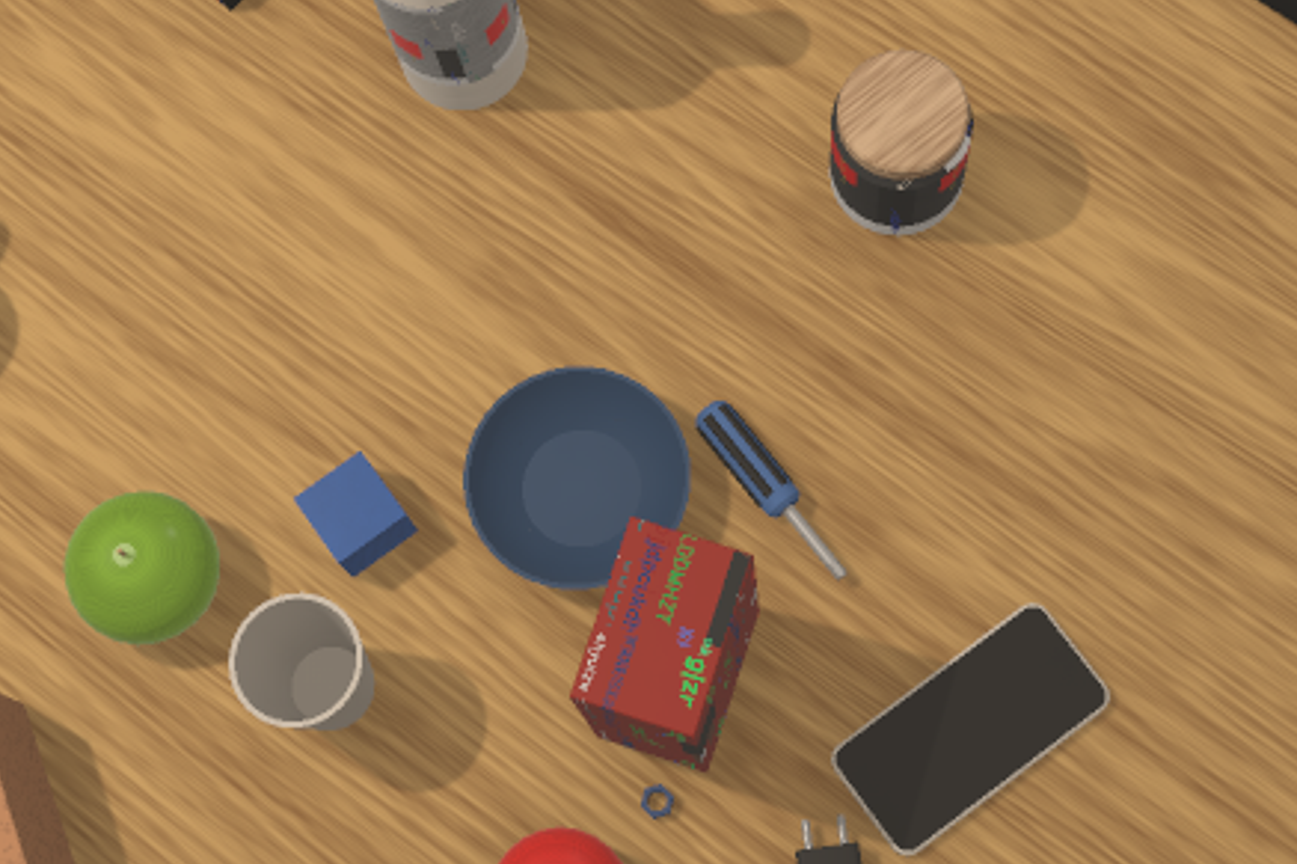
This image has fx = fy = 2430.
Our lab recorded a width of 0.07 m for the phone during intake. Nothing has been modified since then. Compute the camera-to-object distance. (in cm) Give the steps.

True size = 7.0 cm (your figure)
Edge pixels: (929, 675), (1008, 779)
Apparent size = √((1008 - 929)² + (779 - 675)²) = 131 px
Depth = focal length × true size / apparent size = 2430 × 7.0 / 131 = 129.8 cm
